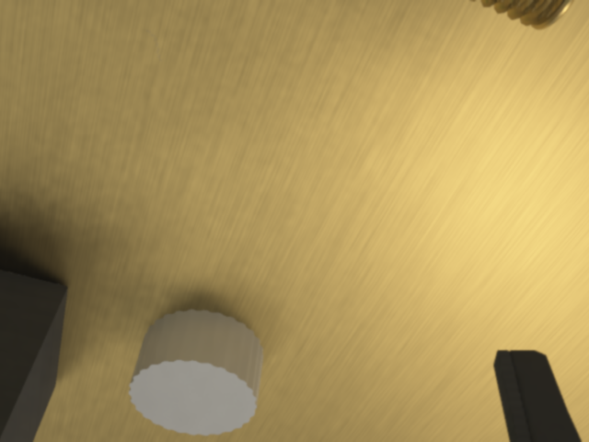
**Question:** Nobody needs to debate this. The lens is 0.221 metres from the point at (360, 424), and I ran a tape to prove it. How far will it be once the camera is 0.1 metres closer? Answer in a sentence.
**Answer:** That comes to 0.121 metres.

